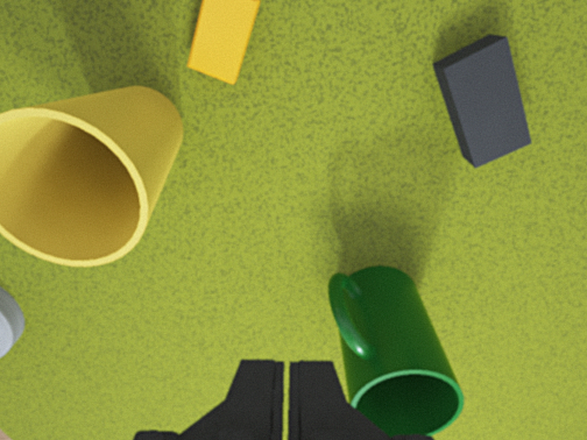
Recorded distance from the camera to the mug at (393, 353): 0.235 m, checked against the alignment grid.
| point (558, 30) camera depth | 0.229 m |
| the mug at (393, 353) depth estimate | 0.235 m |
